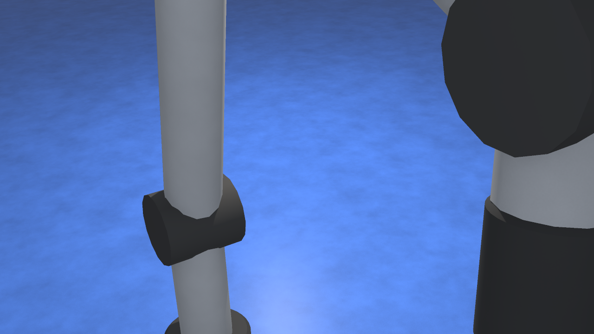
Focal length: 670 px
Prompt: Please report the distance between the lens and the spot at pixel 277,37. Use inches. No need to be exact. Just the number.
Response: 76

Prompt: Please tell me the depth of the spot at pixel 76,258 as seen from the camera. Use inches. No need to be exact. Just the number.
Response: 37

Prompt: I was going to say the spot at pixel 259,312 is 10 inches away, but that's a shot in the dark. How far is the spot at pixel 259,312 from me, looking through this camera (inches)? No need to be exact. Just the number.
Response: 33

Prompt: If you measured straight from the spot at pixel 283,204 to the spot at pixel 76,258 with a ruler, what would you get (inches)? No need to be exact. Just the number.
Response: 13

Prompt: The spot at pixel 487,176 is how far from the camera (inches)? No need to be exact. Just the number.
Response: 45

